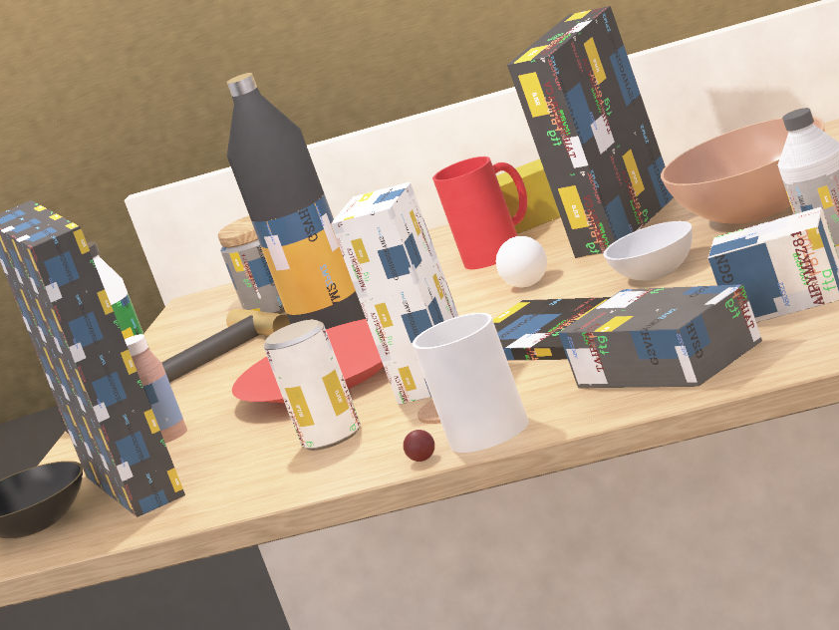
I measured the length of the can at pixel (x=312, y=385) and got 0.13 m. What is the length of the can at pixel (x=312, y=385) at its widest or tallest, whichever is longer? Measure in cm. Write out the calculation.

Actual size ≈ 13.0 cm (given)
No estimate is needed, so the answer is 13.0 cm.
